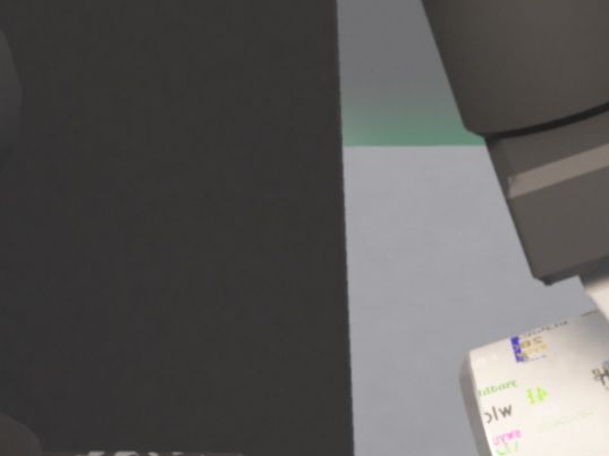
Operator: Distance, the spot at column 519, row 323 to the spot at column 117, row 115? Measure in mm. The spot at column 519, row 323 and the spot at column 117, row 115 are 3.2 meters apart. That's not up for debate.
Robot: 3200
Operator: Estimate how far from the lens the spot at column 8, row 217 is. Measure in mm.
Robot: 1149
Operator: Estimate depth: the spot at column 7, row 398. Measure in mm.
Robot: 1203
